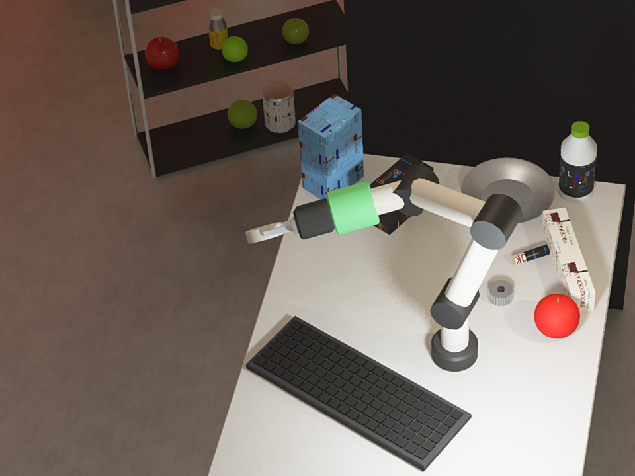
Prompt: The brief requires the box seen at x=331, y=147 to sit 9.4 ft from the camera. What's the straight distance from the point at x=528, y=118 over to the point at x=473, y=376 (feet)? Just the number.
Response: 2.8

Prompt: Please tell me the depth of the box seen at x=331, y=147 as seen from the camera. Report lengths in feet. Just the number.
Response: 10.7

